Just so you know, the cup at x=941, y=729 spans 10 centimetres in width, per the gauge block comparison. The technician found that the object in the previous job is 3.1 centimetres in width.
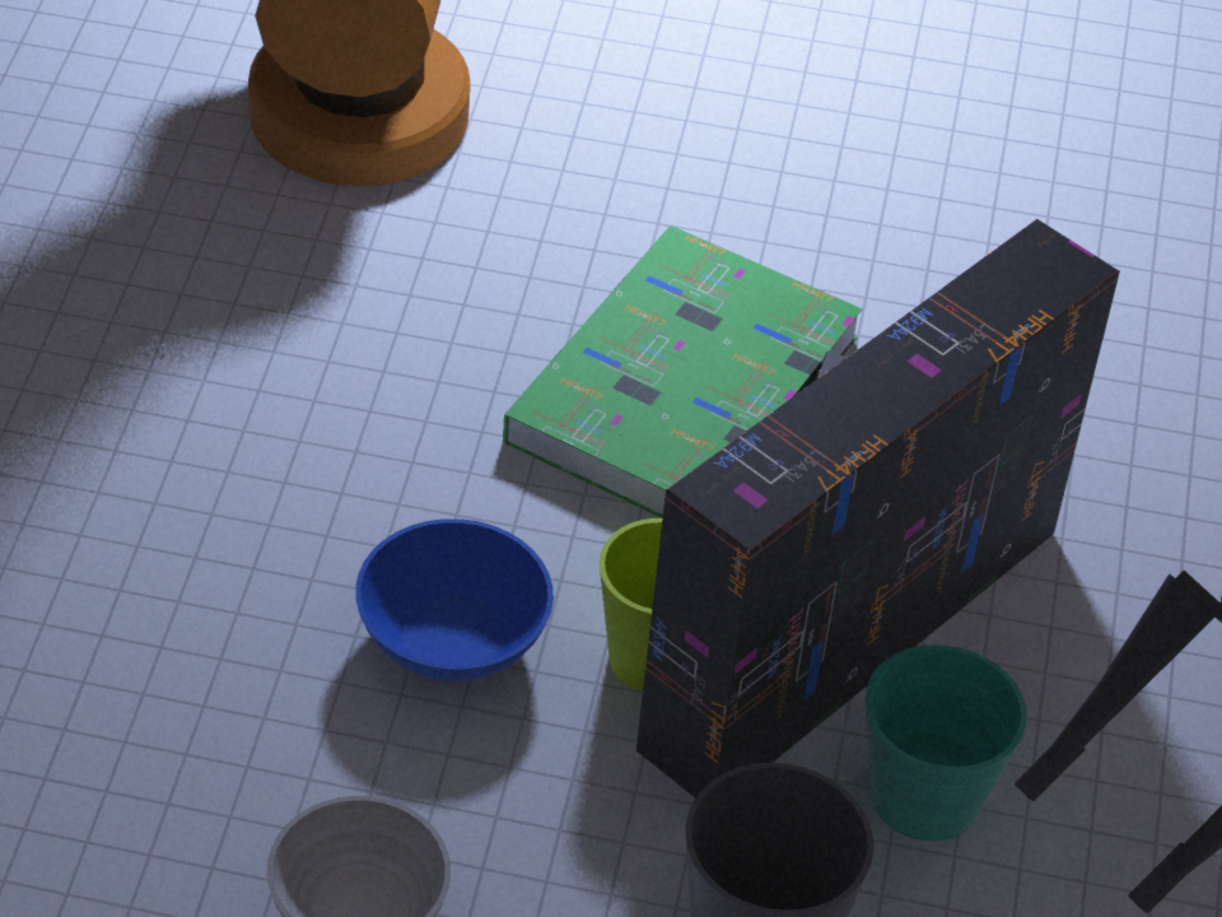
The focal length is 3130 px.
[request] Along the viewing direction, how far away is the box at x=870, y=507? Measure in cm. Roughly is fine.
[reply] ~196 centimetres
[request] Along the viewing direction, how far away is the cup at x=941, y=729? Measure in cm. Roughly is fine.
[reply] ~207 centimetres
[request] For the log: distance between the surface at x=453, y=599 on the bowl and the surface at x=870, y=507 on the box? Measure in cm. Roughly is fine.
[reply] ~34 centimetres
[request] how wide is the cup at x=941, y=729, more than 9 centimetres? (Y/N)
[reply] Y
